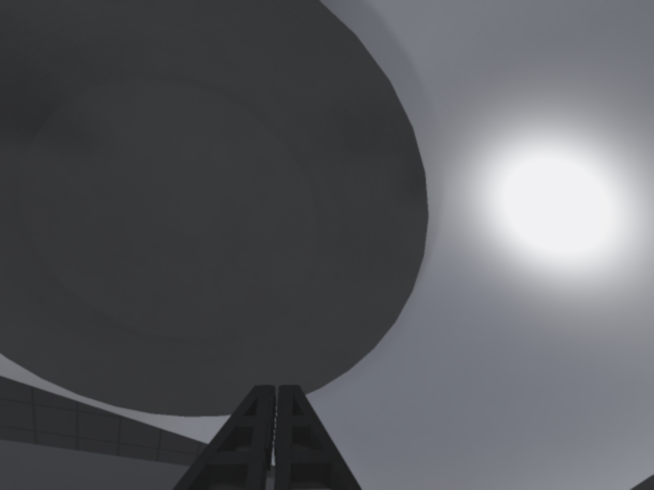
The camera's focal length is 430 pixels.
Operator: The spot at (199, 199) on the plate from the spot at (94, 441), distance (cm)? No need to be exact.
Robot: About 19 cm apart.
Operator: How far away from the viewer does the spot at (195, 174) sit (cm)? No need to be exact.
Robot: Roughly 18 cm.
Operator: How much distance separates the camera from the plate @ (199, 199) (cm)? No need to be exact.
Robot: Close to 19 cm.
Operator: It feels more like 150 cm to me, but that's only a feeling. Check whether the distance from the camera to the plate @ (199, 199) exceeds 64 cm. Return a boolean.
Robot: false
